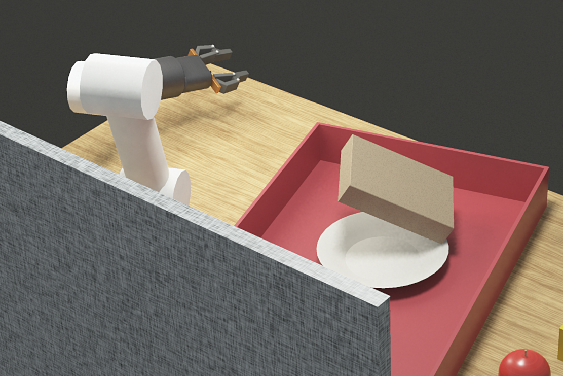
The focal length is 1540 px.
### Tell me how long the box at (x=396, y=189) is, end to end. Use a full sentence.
Along its longest axis, the box at (x=396, y=189) measures 0.19 m.

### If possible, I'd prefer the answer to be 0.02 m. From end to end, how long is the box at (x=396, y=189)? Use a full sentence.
The longest visible dimension of the box at (x=396, y=189) is 0.19 m.

